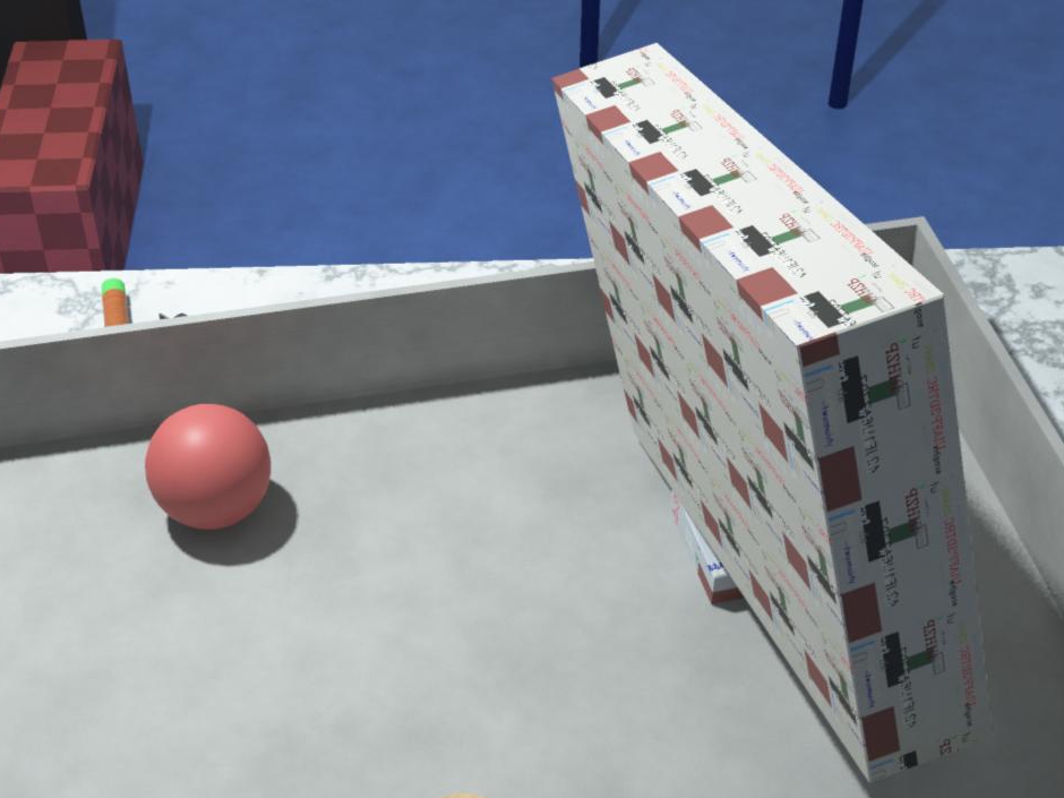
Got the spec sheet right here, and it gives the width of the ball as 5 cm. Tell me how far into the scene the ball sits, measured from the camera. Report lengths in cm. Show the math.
Real size = 5.0 cm, as given
Edges: (164, 510), (252, 422)
Size in the image = sqrt((252 - 164)^2 + (510 - 422)^2) = 124 px
Focal length ≈ 1790 px
Depth = focal length * real size / size in the image = 1790 * 5.0 / 124 = 72.2 cm
